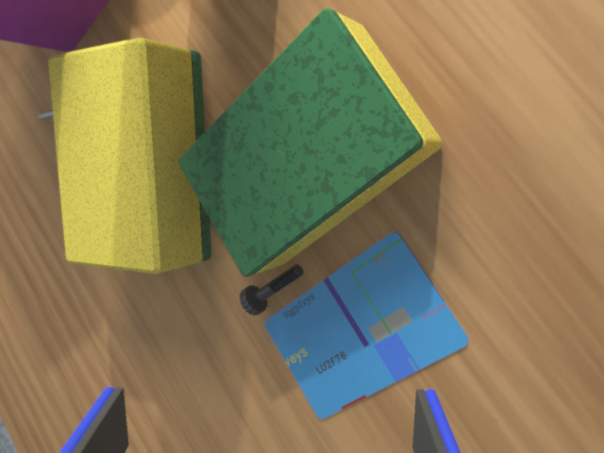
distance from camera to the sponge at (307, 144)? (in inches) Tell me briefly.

Along the camera's viewing axis, the sponge at (307, 144) is 7.7 in out.

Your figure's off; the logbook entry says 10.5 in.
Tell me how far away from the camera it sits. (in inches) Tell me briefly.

The camera is separated from the sponge at (307, 144) by 10.5 in.

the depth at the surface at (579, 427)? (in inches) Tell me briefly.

Seen from the camera, the surface at (579, 427) lies at a depth of 10 in.

